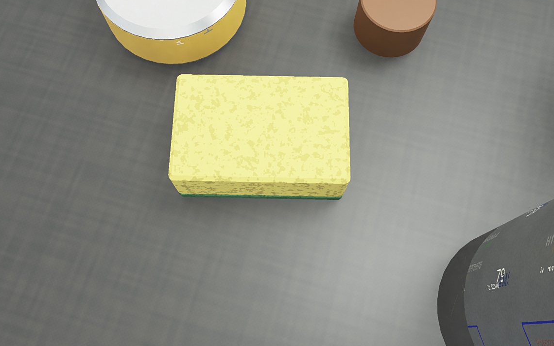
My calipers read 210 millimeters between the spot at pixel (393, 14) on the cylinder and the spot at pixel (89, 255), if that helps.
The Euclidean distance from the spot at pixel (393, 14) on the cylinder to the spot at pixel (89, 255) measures 210 millimeters.
